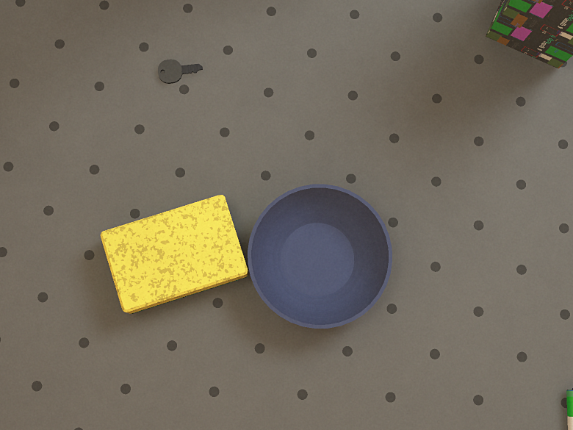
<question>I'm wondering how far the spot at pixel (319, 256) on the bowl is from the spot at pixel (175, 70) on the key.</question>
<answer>8 inches</answer>
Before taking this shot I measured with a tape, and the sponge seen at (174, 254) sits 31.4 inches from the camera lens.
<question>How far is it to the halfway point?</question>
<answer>15.7 inches</answer>
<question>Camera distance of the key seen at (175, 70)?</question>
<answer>33.6 inches</answer>
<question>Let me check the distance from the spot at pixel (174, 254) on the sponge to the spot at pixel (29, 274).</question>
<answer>5.2 inches</answer>
